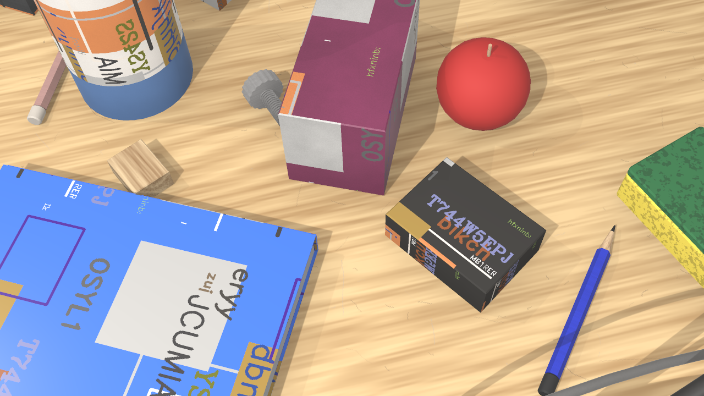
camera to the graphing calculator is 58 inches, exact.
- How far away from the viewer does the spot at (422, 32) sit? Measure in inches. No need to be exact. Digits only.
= 25
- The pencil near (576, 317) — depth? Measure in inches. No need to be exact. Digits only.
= 19
